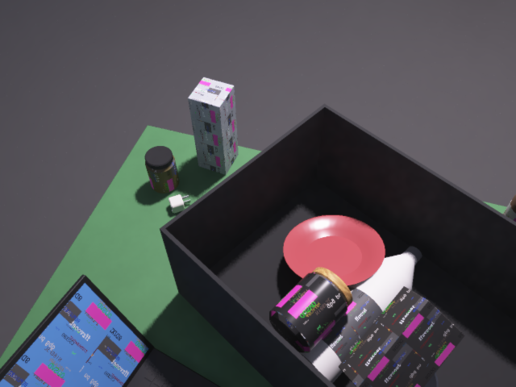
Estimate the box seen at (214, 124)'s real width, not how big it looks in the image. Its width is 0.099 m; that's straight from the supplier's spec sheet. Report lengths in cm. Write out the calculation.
Real size ≈ 9.9 cm (given)
No estimate is needed, so the answer is 9.9 cm.
